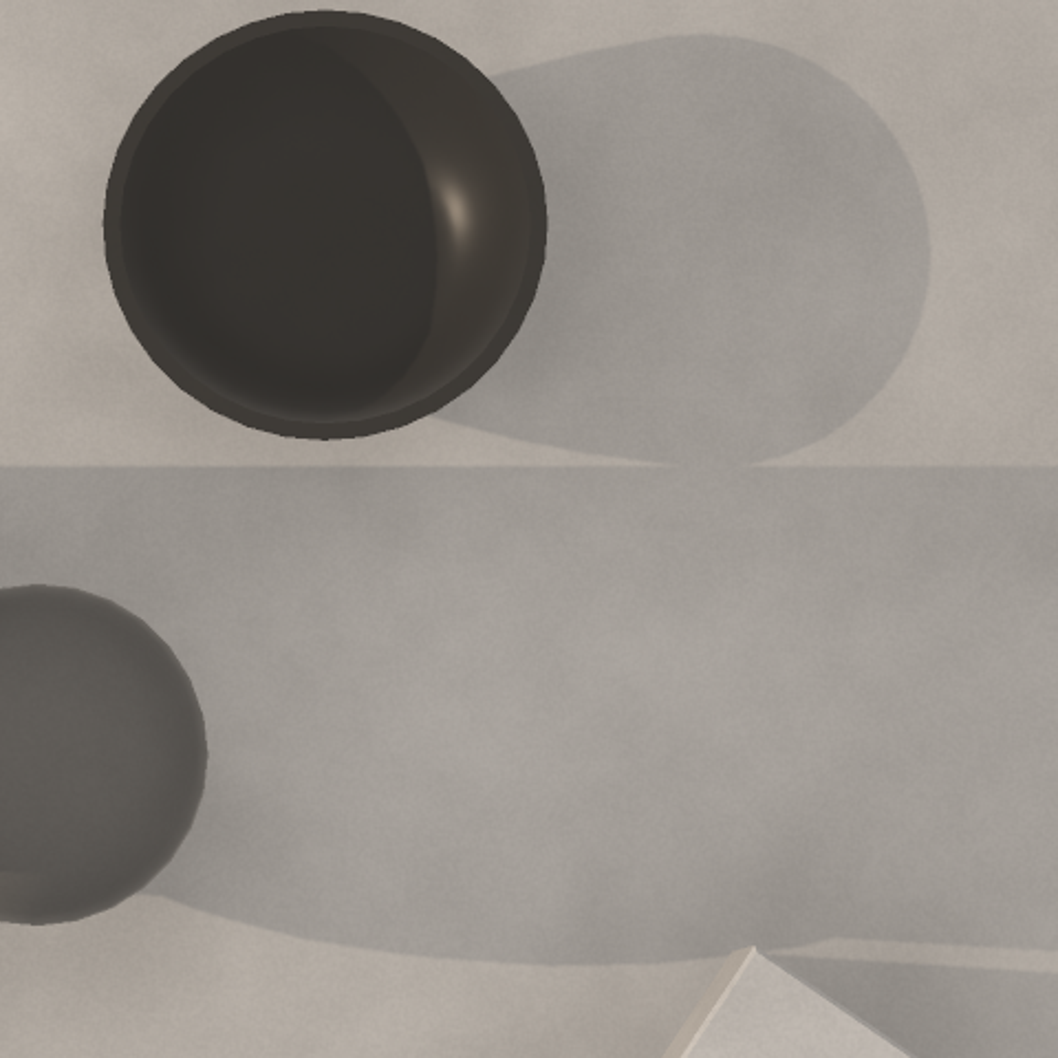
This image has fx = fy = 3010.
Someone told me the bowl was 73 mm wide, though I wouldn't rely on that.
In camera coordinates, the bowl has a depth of 544 mm.
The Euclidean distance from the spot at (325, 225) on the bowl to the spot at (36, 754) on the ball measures 122 mm.
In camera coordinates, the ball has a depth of 475 mm.
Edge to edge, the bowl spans 76 mm.
